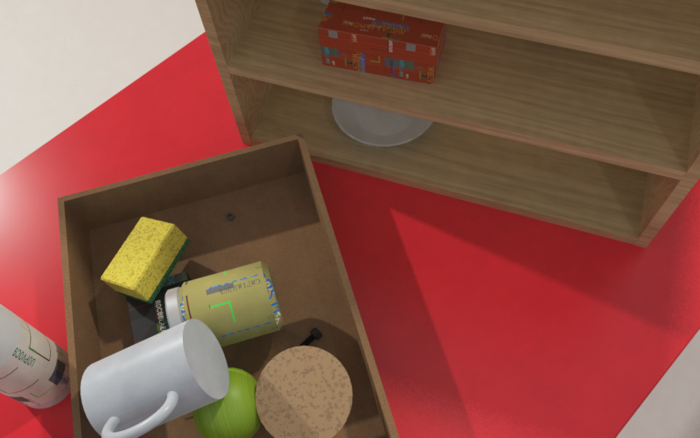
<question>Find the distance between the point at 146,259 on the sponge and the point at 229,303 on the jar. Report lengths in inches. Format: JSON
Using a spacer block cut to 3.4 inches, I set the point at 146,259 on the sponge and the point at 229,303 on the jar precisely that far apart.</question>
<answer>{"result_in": 3.4}</answer>
